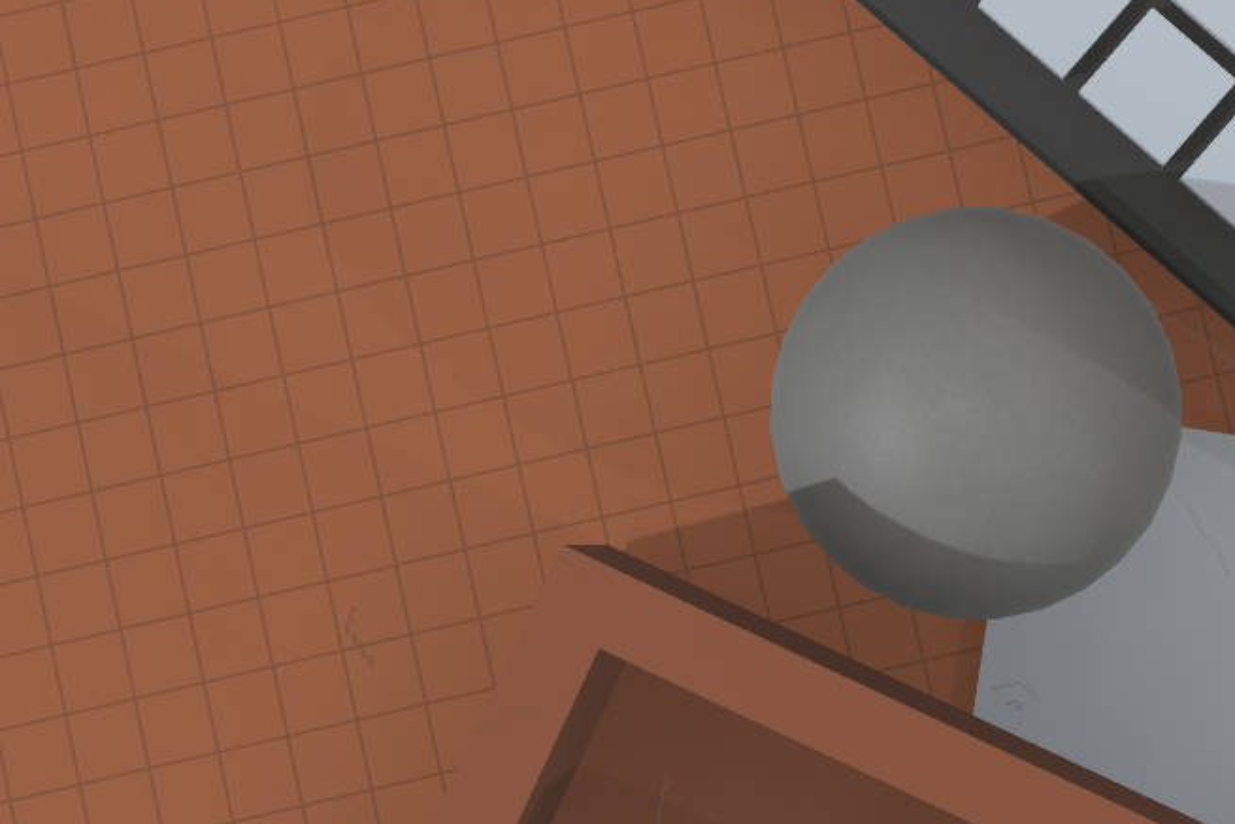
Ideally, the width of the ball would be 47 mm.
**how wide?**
55 mm

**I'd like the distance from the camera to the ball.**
474 mm

